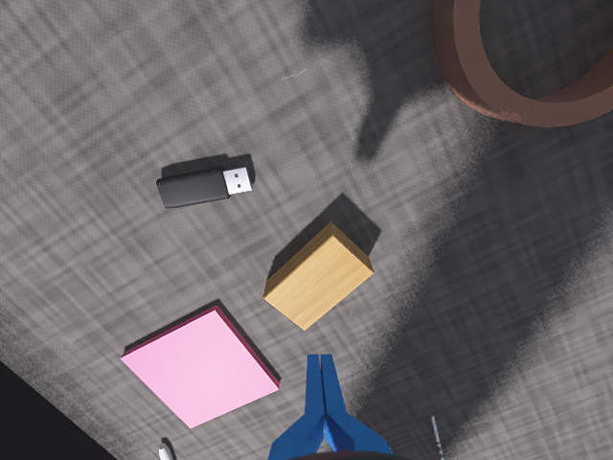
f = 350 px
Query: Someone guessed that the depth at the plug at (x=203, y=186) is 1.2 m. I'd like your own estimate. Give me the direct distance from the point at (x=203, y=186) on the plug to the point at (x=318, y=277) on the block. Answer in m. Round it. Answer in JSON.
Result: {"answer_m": 0.07}
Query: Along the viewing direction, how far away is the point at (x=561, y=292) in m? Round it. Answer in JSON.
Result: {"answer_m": 0.21}
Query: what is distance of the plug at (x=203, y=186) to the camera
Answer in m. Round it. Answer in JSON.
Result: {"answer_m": 0.18}
